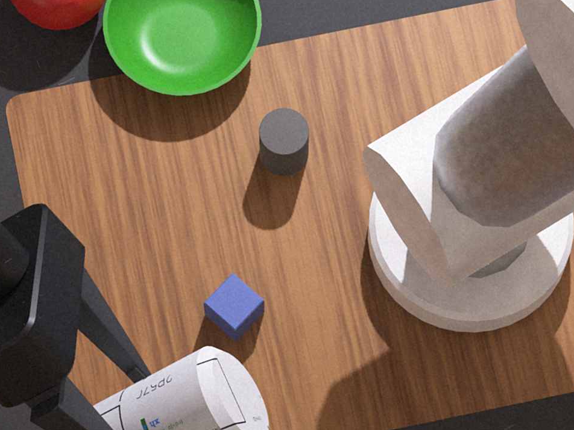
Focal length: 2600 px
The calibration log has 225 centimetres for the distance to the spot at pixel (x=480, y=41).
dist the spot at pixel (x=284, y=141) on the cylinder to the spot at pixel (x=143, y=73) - 15 centimetres
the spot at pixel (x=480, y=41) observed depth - 225 centimetres
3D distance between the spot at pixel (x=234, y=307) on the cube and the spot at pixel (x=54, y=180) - 20 centimetres
